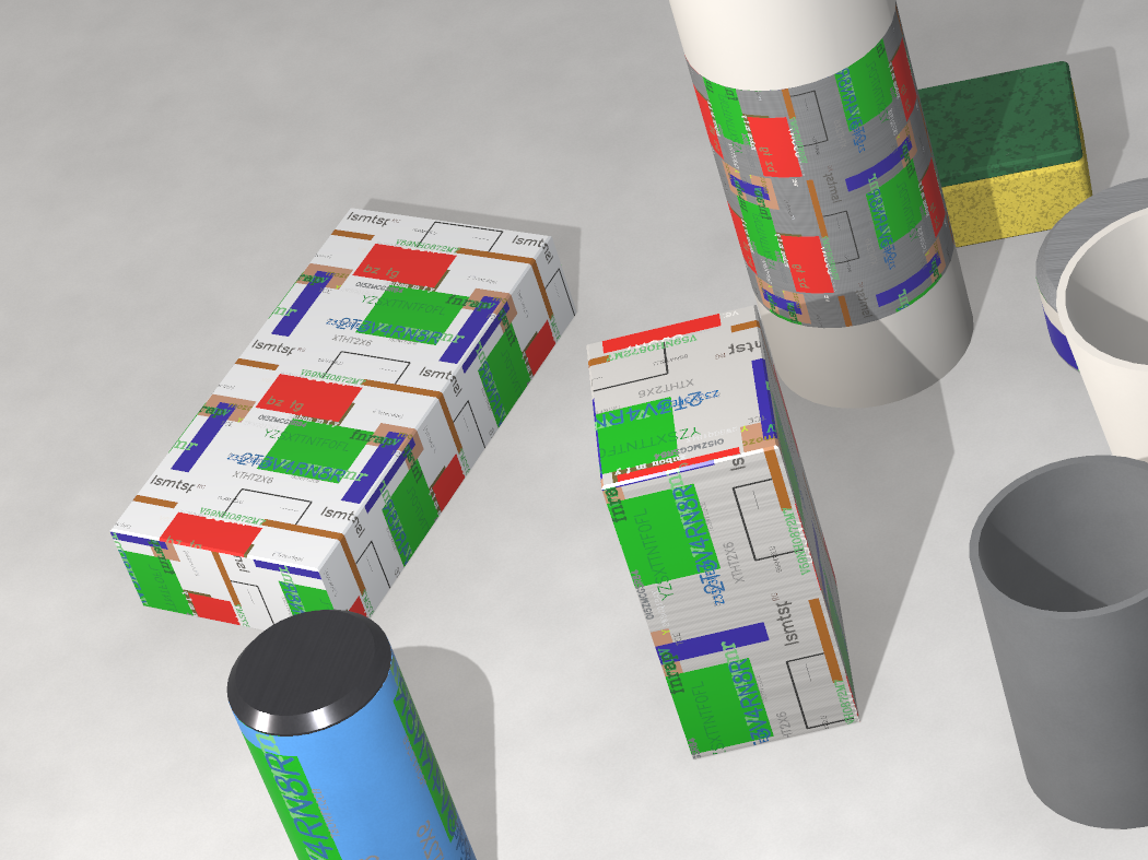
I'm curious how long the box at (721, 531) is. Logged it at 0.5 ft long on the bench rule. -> It's 0.5 ft long.
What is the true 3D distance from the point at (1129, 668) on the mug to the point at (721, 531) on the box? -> Straight line: 0.5 ft.
